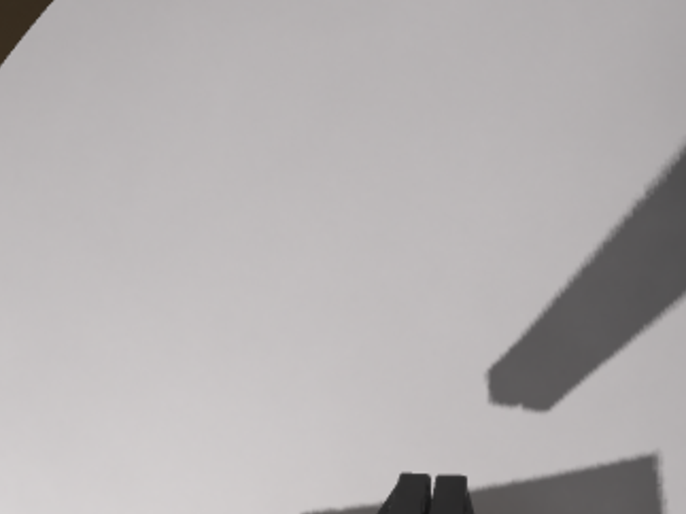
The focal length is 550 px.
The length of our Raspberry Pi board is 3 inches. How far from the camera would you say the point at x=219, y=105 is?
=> The point at x=219, y=105 is at a depth of 5.8 inches.
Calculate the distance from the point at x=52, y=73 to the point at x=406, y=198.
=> Measured in 3D, the distance from the point at x=52, y=73 to the point at x=406, y=198 is 5.2 inches.
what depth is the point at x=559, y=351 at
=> The distance from the camera to the point at x=559, y=351 is 5 inches.
